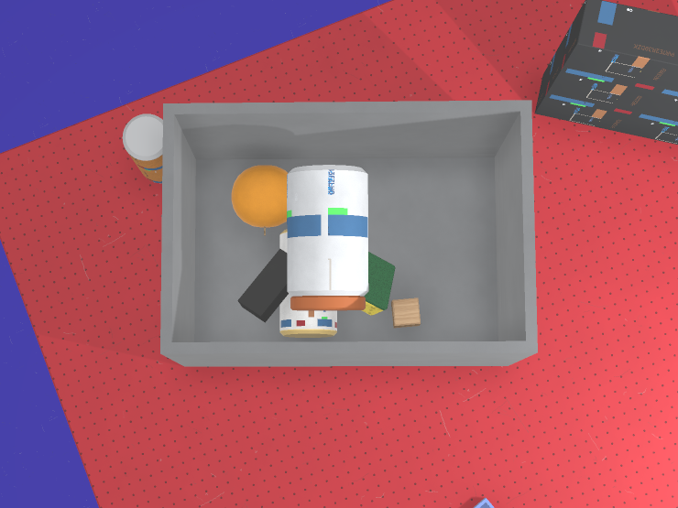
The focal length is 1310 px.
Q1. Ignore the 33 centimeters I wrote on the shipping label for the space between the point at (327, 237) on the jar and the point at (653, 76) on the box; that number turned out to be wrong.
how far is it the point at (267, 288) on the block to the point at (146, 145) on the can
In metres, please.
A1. approx 0.21m

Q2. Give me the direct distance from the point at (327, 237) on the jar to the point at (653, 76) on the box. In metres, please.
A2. approx 0.37m

